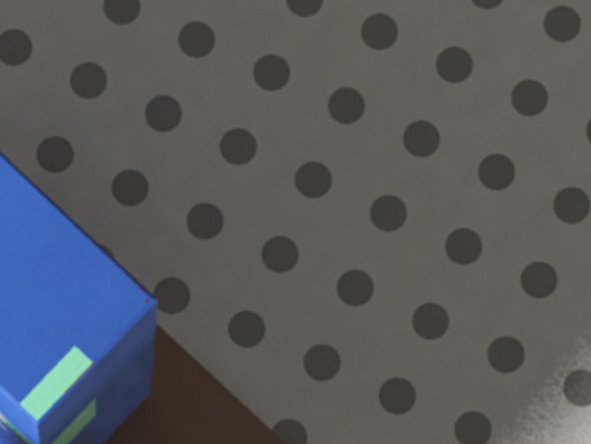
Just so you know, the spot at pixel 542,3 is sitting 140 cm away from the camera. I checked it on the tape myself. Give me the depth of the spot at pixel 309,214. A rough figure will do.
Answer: about 139 cm
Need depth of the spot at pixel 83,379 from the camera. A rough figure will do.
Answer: about 120 cm
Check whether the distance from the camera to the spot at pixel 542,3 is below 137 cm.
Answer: no
